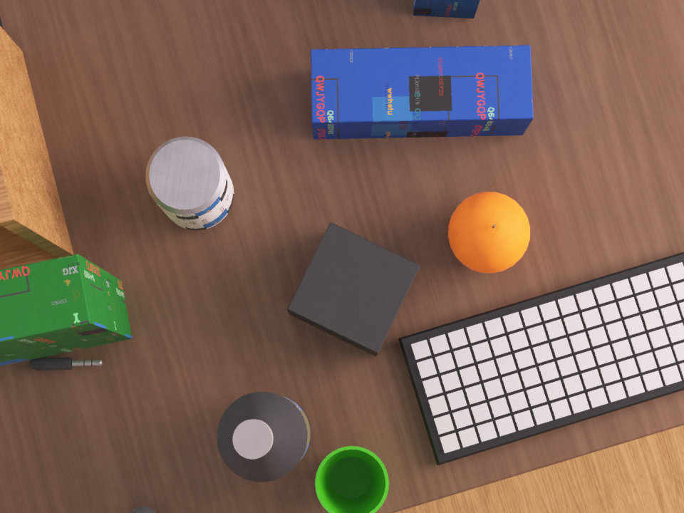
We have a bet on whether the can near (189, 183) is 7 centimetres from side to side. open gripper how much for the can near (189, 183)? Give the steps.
Depth: about 119.4 cm
Endpoints: (154, 201), (224, 166)
Span in the image = sqrt((224 - 154)^2 + (201 - 166)^2) = 78 px
Focal length: about 1290 px
Physical span = depth * span in the image / focal length = 119.4 * 78 / 1290 = 7.2 cm
